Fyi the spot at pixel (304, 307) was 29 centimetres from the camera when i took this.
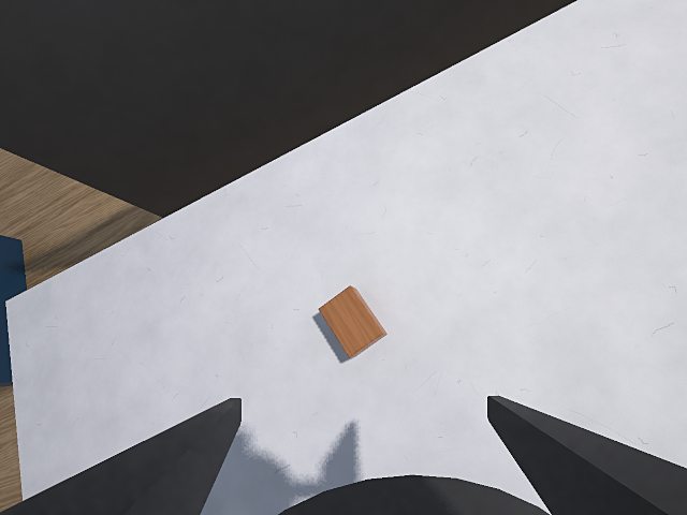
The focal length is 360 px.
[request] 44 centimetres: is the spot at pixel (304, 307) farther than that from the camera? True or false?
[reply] false
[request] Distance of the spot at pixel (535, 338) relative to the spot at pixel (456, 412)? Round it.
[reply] 7 centimetres
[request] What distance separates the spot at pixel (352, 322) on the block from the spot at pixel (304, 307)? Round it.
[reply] 5 centimetres
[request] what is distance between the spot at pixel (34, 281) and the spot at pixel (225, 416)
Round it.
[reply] 132 centimetres
